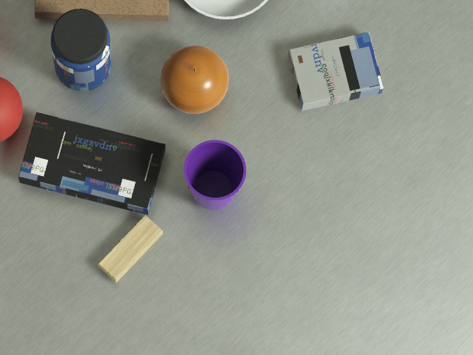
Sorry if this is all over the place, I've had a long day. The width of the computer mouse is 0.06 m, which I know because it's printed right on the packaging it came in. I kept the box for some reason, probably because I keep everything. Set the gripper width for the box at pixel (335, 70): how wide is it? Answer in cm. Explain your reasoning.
Distance from the camera ≈ 251.5 cm
Endpoints: (294, 80), (376, 62)
Span in pixels = √((376 − 294)² + (80 − 62)²) = 84 px
Focal length ≈ 2270 px
True span = distance from the camera × span in pixels ÷ focal length = 251.5 × 84 ÷ 2270 = 9.3 cm
